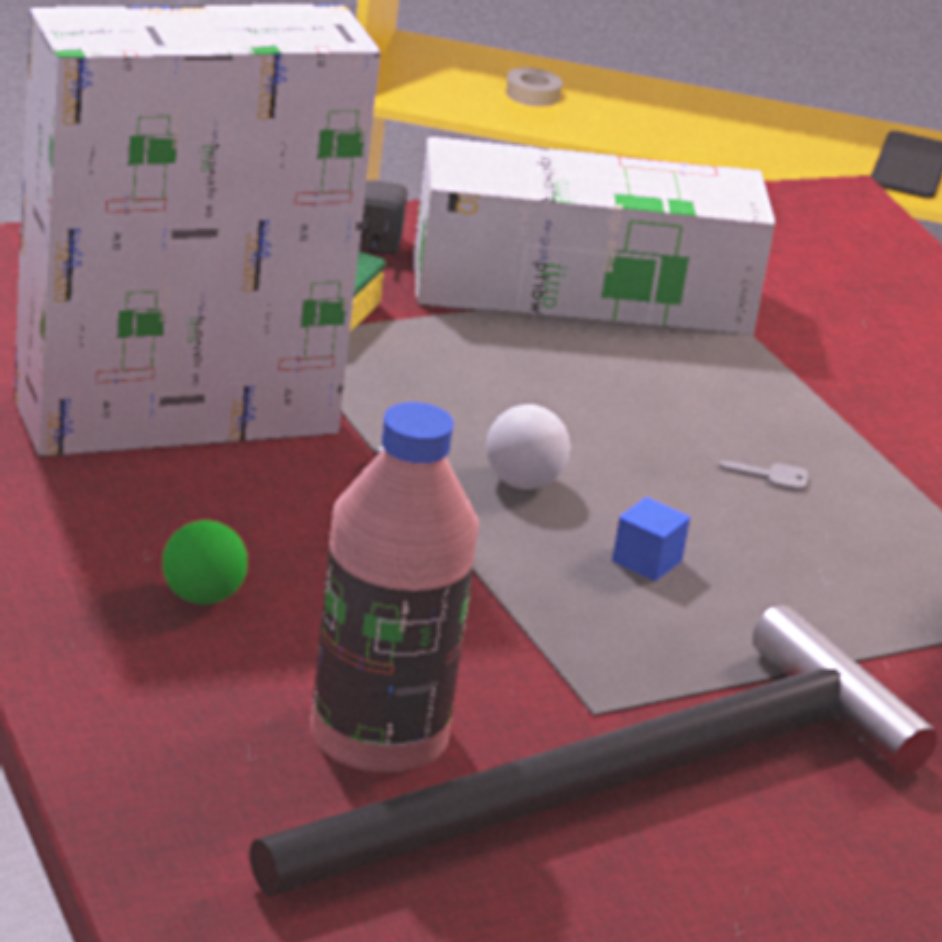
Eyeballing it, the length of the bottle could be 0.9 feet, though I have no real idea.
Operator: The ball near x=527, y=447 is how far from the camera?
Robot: 4.9 feet.
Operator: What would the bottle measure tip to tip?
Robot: 0.6 feet.
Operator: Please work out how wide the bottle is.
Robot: 0.2 feet.
